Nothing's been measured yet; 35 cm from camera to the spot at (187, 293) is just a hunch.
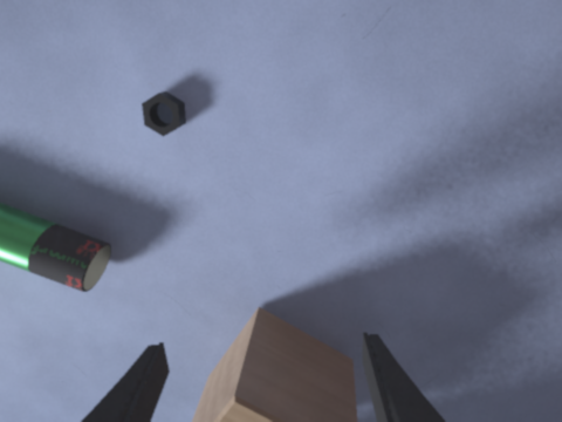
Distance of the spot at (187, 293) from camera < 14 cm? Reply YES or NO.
NO.
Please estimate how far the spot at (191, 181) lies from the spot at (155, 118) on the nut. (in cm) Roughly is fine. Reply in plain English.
A string stretched from the spot at (155, 118) on the nut to the spot at (191, 181) would measure 3 cm.
